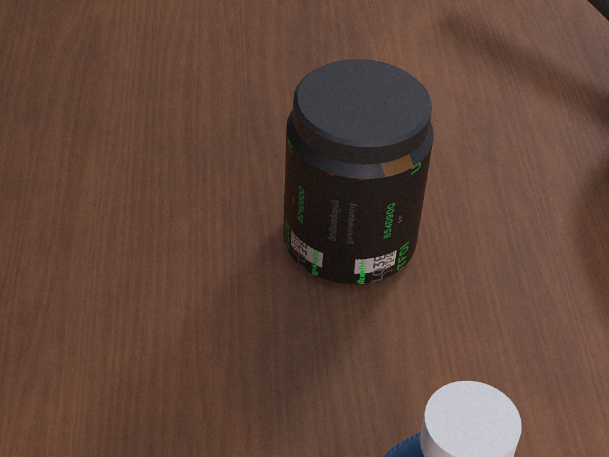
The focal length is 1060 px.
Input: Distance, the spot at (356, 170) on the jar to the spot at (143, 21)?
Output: It comes to 29.5 centimeters.
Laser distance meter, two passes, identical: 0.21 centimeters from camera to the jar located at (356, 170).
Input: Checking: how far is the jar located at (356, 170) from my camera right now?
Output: I think there's been a mix-up: it looks like 51.8 centimeters, not 0.21 centimeters.
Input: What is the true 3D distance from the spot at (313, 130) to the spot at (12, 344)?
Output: Around 19.1 centimeters.
